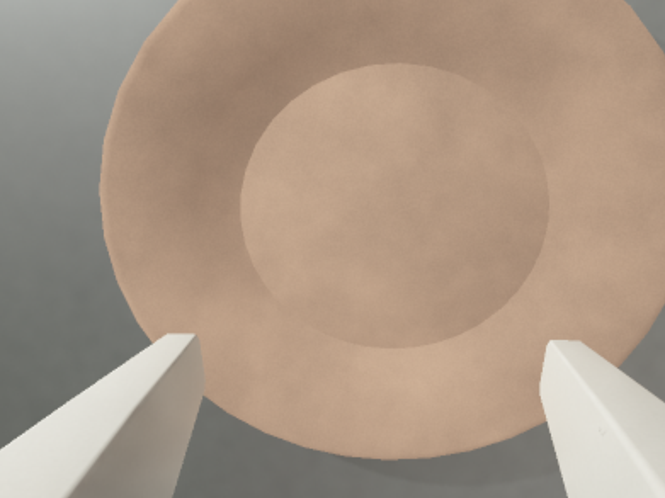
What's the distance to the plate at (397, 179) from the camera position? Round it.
0.22 meters

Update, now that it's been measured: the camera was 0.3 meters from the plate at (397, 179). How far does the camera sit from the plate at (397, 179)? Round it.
0.3 meters

